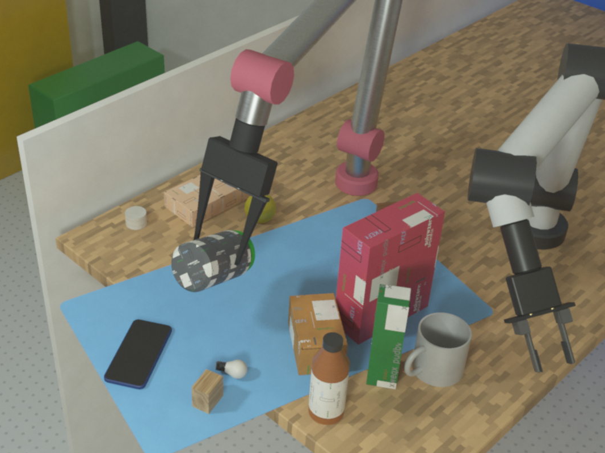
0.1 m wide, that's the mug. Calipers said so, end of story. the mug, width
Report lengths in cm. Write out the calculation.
Actual size ≈ 10.0 cm (from the question)
No estimate is needed, so the answer is 10.0 cm.
